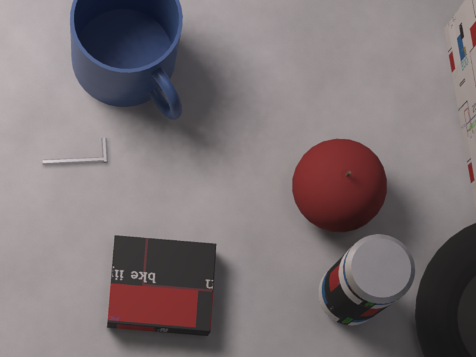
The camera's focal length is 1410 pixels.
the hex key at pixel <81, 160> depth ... 1205 millimetres
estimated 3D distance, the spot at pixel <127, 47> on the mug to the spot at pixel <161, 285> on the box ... 216 millimetres
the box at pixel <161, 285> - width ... 84 millimetres
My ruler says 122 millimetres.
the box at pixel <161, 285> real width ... 122 millimetres
